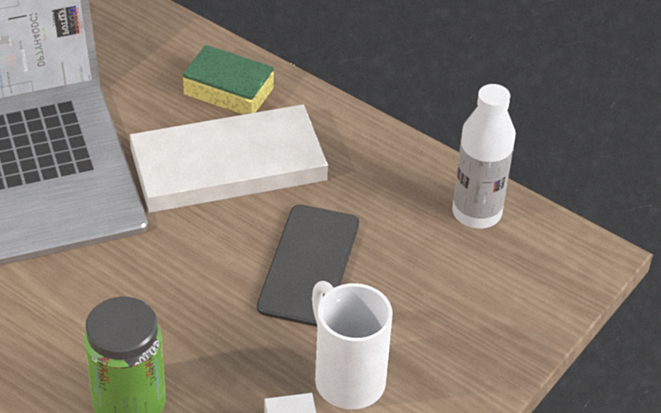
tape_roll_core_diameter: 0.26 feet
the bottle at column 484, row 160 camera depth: 5.1 feet
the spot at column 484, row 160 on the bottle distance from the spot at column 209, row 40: 1.4 feet
